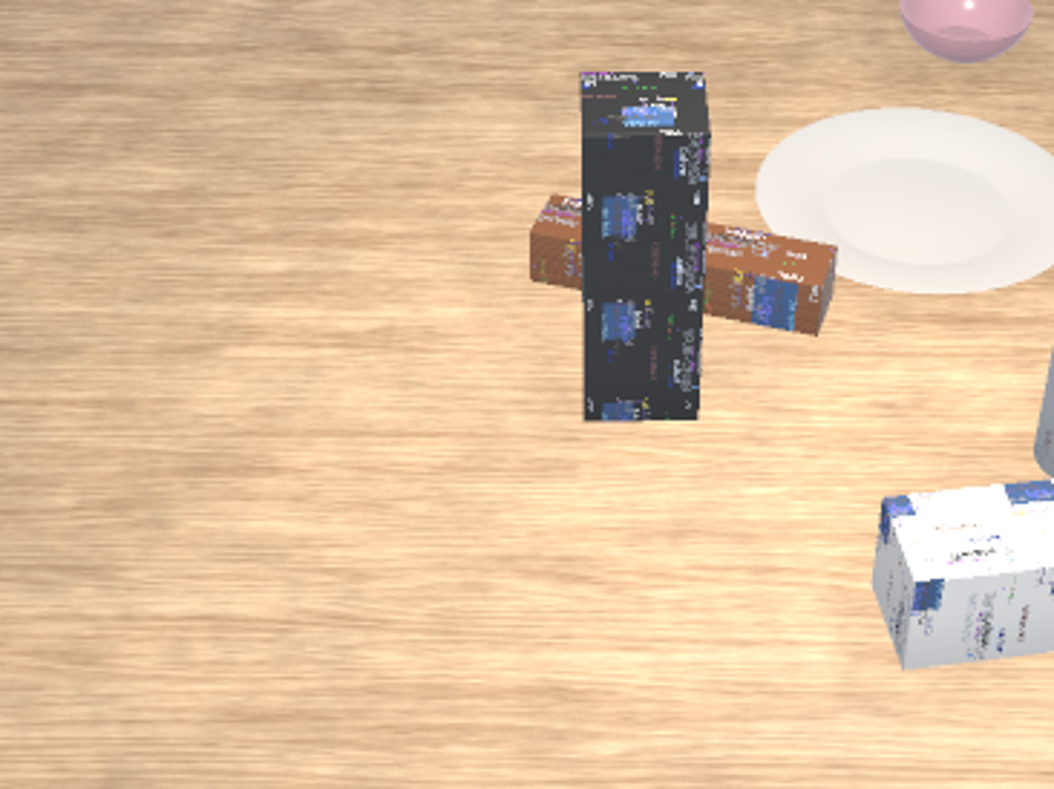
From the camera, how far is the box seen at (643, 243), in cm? 111.5
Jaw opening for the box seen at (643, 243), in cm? 7.1
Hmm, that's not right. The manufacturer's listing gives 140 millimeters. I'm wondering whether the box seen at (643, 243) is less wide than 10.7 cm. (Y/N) N
